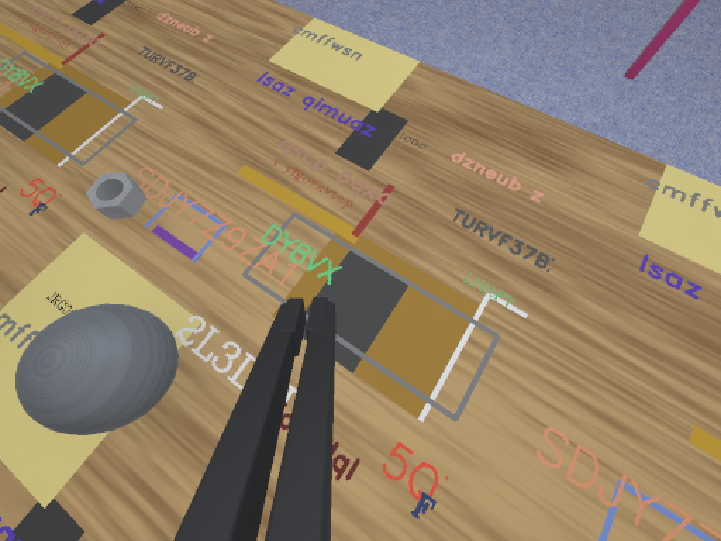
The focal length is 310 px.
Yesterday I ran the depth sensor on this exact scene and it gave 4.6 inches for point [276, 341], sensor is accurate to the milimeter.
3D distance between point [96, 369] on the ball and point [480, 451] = 8.7 inches.
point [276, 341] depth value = 4.6 inches.
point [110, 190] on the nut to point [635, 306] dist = 16.8 inches.
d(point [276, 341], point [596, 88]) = 97.8 inches.
